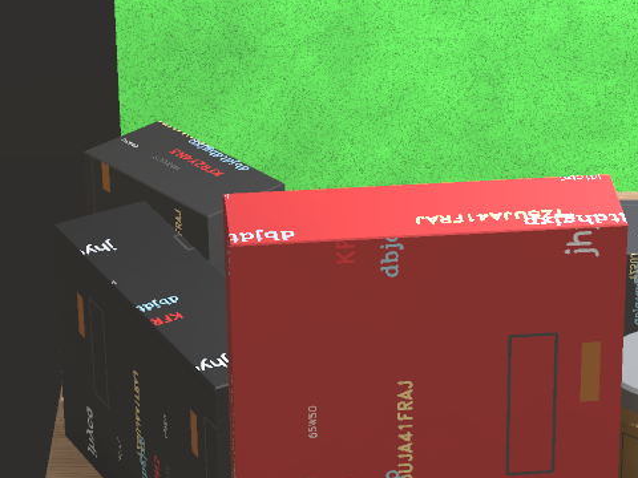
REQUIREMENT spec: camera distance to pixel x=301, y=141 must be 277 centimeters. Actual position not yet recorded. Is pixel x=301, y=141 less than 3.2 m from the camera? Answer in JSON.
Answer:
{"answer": true}
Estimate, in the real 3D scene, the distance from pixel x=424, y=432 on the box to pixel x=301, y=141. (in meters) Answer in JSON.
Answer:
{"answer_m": 0.92}
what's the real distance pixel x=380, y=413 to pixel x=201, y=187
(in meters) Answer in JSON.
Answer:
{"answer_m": 0.46}
